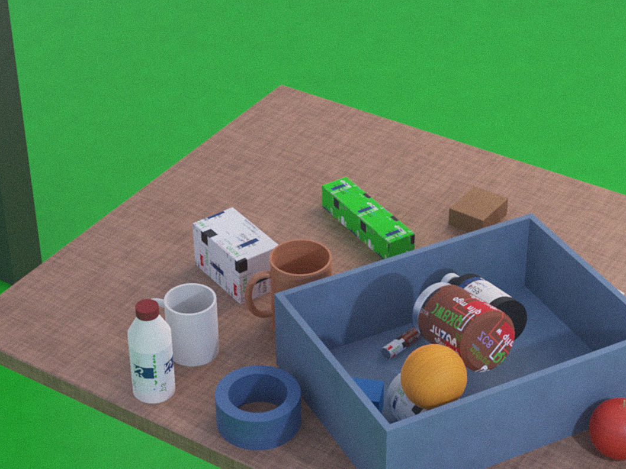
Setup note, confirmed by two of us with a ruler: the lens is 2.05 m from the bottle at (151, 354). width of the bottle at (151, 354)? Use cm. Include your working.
Distance from the camera ≈ 205.0 cm, as given
Edge pixels: (129, 353), (172, 349)
Apparent size = sqrt((172 - 129)^2 + (353 - 349)^2) = 43 px
Focal length ≈ 1590 px
Real size = distance from the camera * apparent size / focal length = 205.0 * 43 / 1590 = 5.5 cm
